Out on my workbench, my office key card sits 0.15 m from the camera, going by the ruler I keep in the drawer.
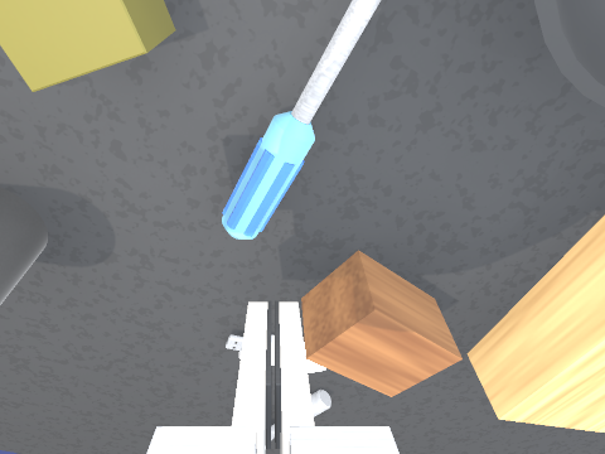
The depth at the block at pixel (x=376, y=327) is 0.113 m.
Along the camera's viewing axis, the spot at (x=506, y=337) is 0.154 m out.
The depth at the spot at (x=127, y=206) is 0.112 m.
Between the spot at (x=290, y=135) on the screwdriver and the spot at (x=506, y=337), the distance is 0.128 m.
